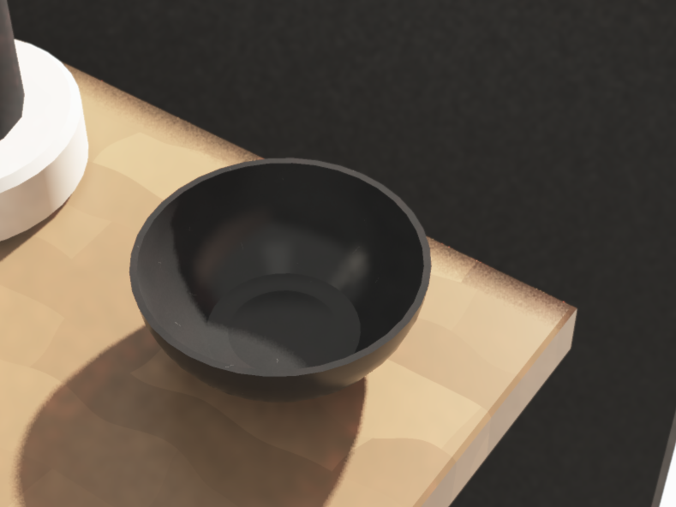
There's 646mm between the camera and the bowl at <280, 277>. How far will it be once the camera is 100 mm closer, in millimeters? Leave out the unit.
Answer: 546
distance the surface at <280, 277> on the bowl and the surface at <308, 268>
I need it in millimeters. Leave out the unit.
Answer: 13
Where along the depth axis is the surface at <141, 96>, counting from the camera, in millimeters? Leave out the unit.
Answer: 1008
